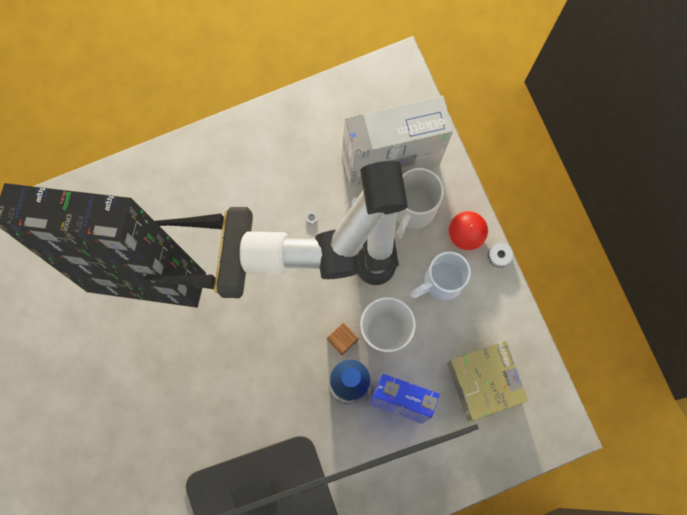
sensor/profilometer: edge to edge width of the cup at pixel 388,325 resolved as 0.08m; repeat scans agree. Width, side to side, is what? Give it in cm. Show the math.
True size ≈ 8.0 cm, as given
No estimate is needed, so the answer is 8.0 cm.
